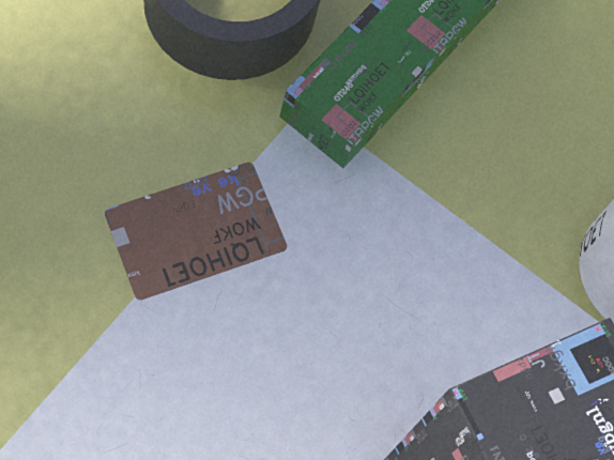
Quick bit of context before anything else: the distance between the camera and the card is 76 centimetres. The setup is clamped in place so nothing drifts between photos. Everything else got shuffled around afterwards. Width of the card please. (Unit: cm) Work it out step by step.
Depth = 76.0 cm (from the question)
Opposite edges: (180, 184), (211, 275)
Apparent span = √((211 − 180)² + (275 − 184)²) = 96 px
Focal length ≈ 1420 px
True span = depth × apparent span ÷ focal length = 76.0 × 96 ÷ 1420 = 5.1 cm
